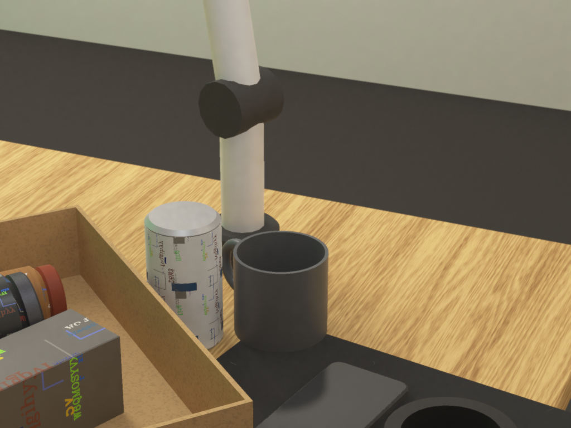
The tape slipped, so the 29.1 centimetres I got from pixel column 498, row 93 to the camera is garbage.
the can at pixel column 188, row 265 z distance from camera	119.8 centimetres
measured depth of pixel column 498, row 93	357.3 centimetres
